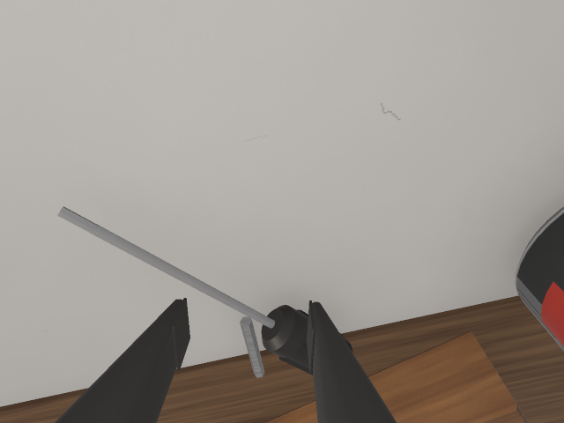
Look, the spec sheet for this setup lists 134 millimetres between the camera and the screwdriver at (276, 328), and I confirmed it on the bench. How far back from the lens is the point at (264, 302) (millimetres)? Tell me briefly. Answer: 149 millimetres.
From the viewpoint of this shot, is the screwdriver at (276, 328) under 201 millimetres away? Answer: yes
